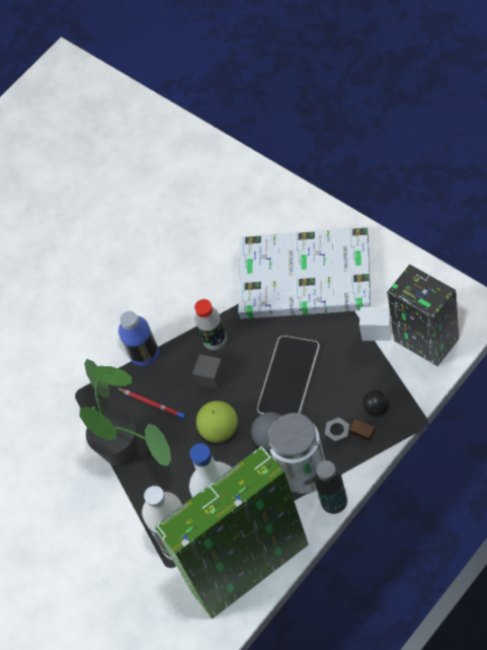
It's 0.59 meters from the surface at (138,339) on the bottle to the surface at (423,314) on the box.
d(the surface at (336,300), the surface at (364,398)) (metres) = 0.24
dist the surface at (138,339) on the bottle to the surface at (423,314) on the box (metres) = 0.59
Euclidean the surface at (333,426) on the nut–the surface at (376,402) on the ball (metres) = 0.1
